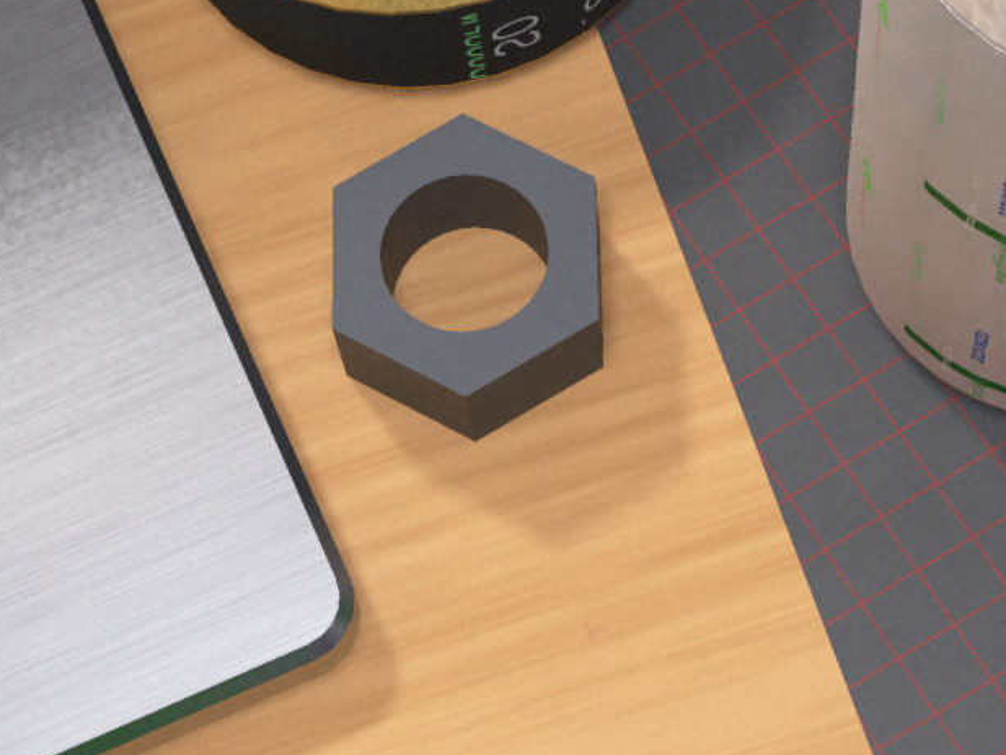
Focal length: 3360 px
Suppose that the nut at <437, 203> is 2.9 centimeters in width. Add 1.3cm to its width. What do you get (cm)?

4.2cm

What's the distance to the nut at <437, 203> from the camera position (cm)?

37.4cm

